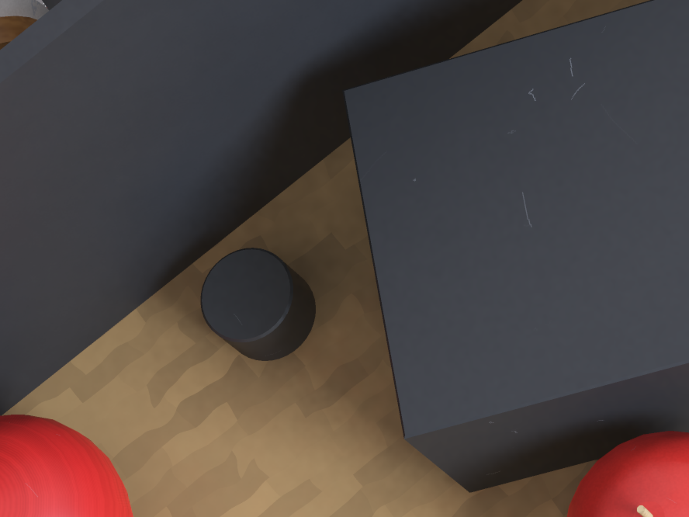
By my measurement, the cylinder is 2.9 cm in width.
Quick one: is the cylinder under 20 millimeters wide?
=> no
